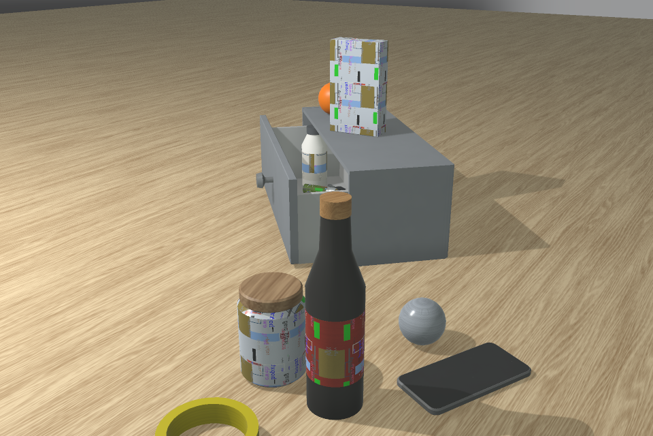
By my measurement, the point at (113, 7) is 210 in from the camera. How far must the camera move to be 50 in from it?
160 in
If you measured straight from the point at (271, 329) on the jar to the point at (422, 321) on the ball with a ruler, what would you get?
Approx. 7.4 in
